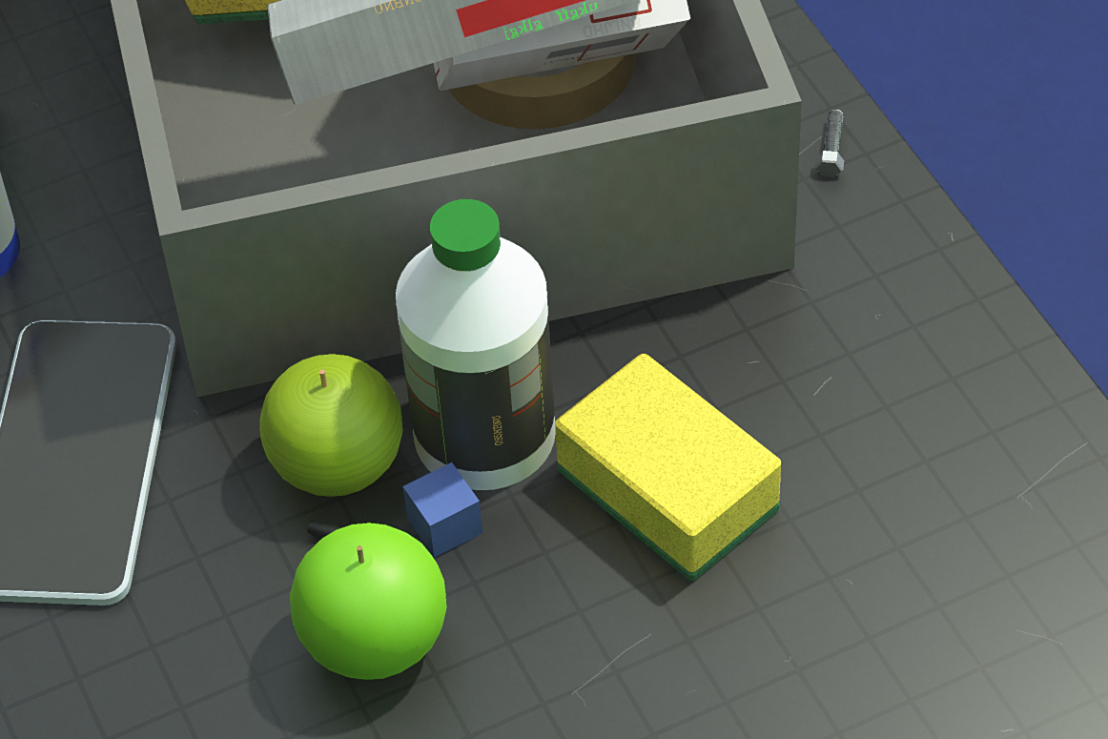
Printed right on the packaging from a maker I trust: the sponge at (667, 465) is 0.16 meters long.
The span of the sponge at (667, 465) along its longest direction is 0.16 meters.
